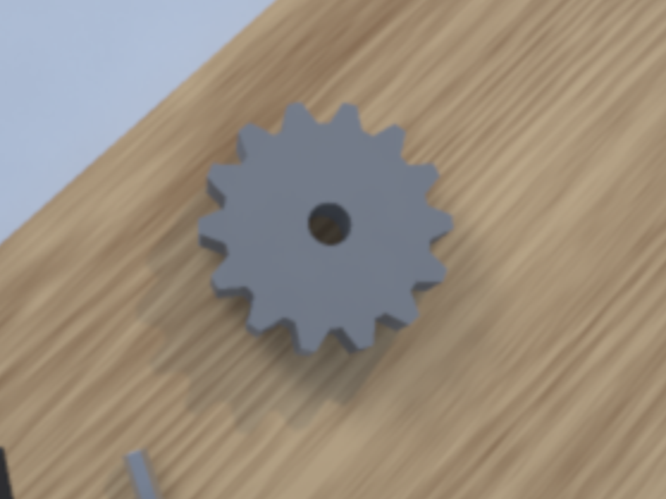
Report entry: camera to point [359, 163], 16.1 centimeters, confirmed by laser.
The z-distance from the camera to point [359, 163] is 16.1 centimeters.
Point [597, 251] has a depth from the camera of 17.6 centimeters.
